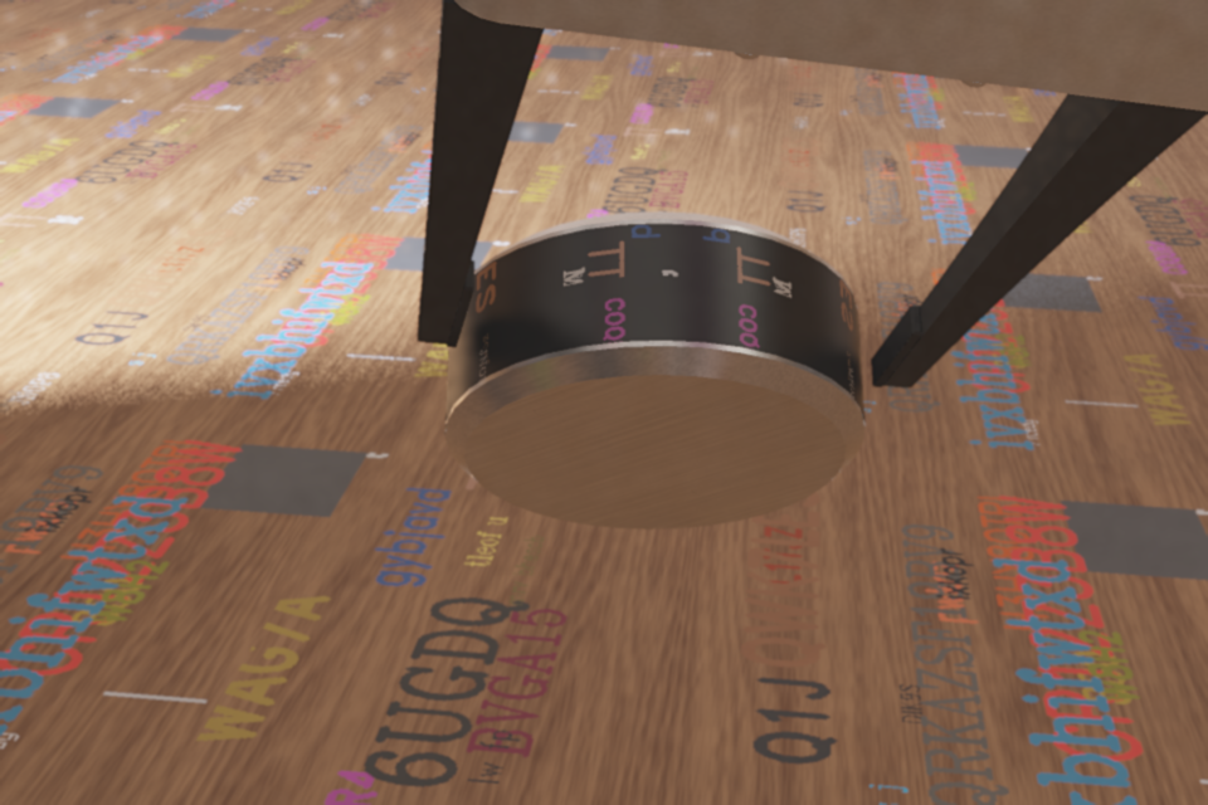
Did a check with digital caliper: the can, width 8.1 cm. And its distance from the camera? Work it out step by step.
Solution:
True span = 8.1 cm, as given
Edge pixels: (448, 370), (861, 370)
Span in the image = 861 − 448 = 413 px
Focal length ≈ 1940 px
Distance = focal length × true span ÷ span in the image = 1940 × 8.1 ÷ 413 = 38.0 cm
